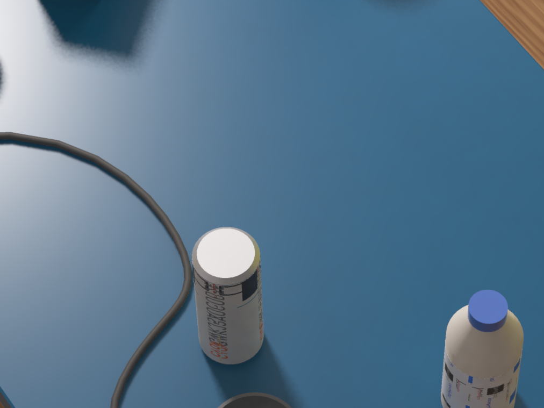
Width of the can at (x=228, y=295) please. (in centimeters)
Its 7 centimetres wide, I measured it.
7
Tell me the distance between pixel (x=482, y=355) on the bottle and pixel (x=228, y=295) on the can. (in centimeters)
27
